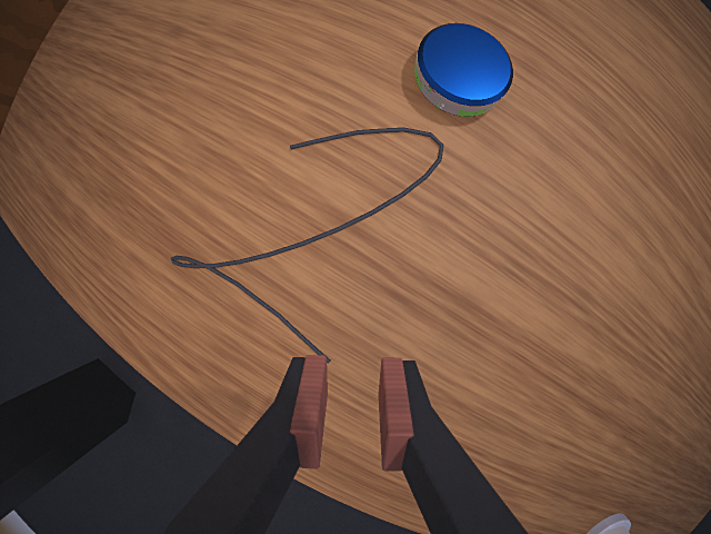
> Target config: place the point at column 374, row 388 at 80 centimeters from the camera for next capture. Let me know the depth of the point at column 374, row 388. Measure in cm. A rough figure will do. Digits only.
30
